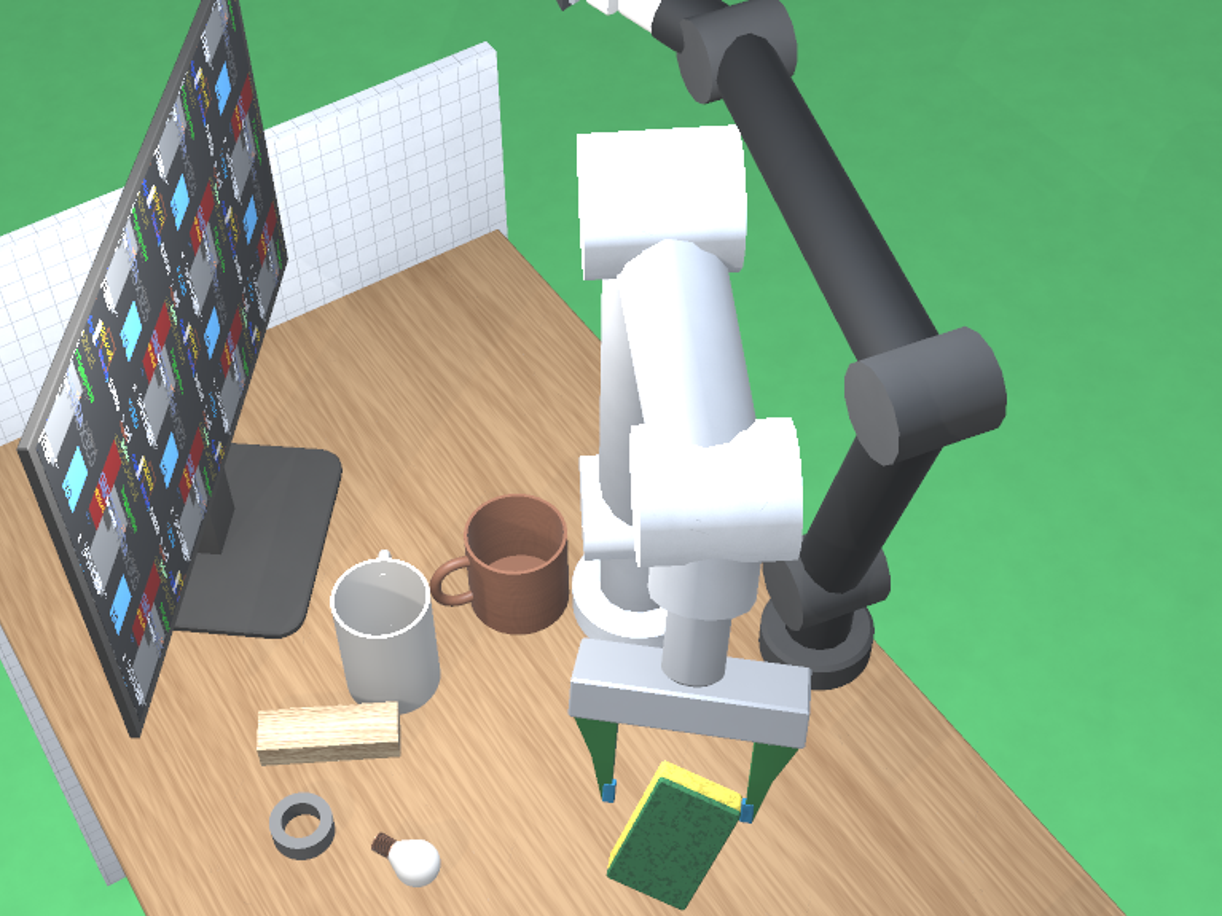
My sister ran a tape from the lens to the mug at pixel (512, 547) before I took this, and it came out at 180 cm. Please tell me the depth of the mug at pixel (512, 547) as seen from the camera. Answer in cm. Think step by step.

Distance = 180.0 cm (given)
No estimate is needed, so the answer is 180.0 cm.
